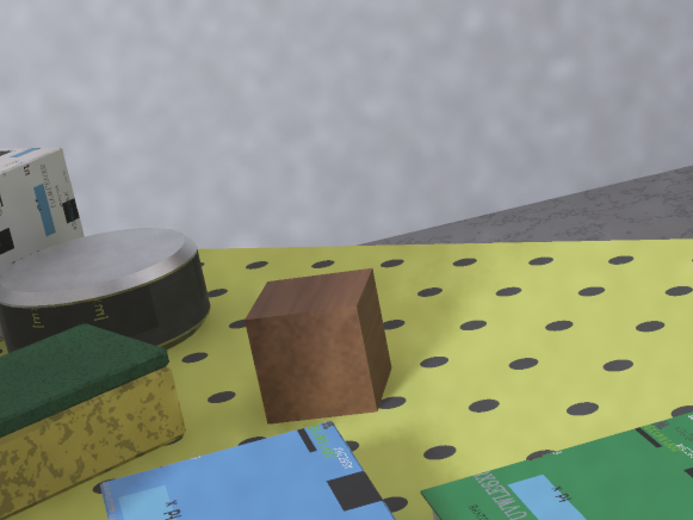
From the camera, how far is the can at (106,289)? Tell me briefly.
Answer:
The can at (106,289) sits about 62.2 centimeters away.
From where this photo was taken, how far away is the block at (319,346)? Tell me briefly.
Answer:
About 53.6 centimeters from the camera.
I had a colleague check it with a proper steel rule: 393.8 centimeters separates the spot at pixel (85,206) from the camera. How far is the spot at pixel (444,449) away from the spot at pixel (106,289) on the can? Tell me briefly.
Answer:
Straight line: 19.7 centimeters.
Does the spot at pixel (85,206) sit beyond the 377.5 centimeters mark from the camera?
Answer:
Yes.
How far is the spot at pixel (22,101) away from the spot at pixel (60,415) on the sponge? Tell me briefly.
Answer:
336.9 centimeters
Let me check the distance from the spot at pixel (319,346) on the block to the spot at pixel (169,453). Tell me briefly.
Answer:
Straight line: 6.8 centimeters.
